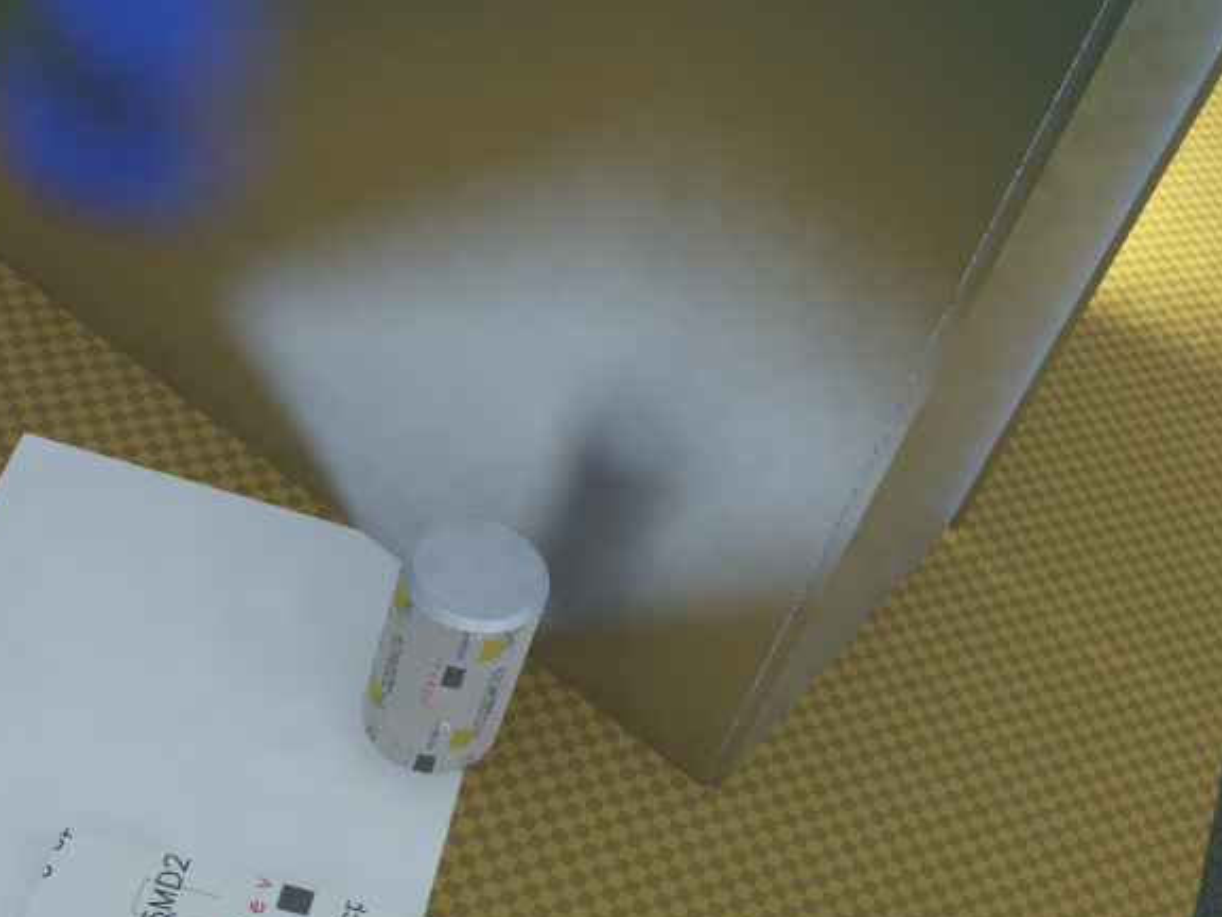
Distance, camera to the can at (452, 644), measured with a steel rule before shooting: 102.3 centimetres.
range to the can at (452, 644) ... 102.3 centimetres
